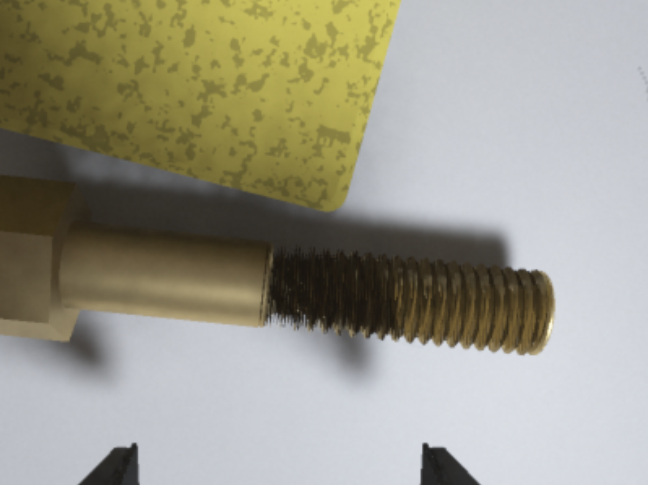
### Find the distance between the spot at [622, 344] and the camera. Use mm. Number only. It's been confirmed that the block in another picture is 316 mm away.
151

